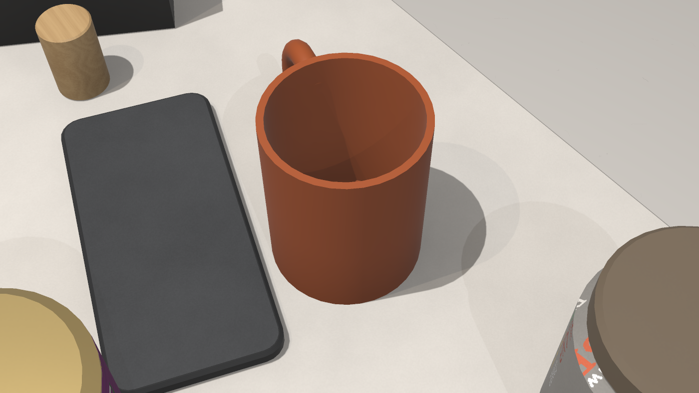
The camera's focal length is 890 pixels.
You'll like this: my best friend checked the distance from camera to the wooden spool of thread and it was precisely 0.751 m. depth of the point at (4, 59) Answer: approx. 0.468 m
